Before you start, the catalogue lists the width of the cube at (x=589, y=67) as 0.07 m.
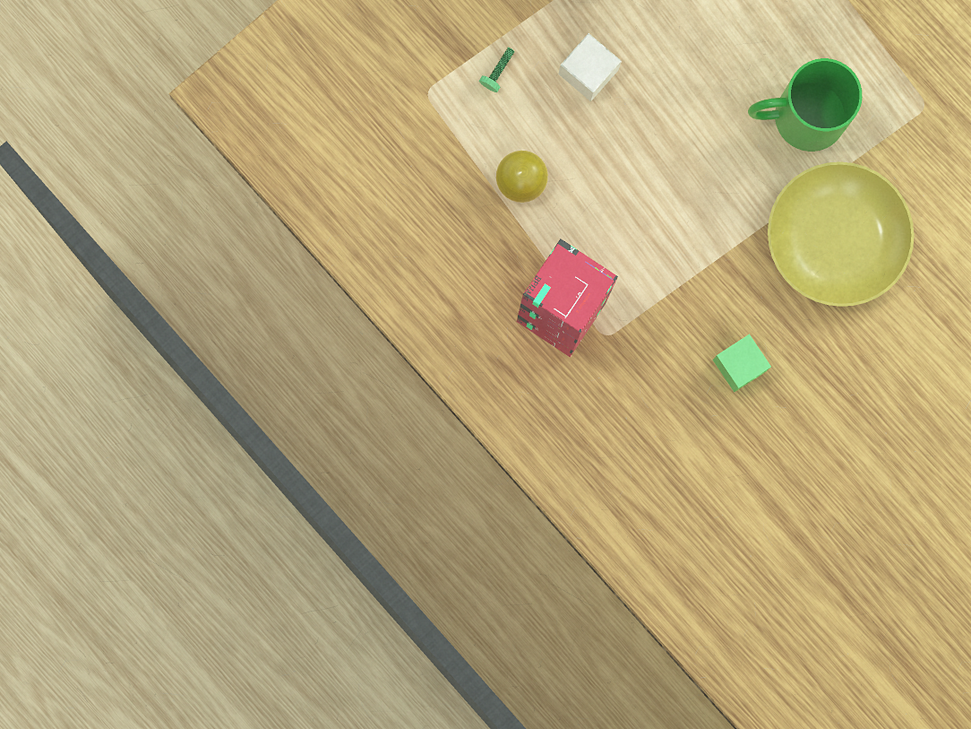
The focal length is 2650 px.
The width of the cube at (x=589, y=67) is 0.07 m.
